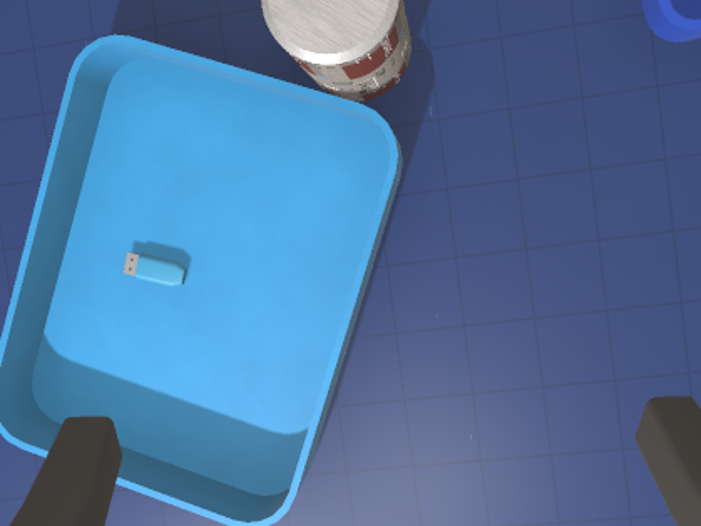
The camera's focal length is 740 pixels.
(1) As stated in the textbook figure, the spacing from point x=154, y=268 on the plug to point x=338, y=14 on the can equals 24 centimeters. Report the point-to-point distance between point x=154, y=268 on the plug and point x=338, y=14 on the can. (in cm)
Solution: 24 centimeters.
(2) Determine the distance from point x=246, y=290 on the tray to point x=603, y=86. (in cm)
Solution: 28 centimeters.
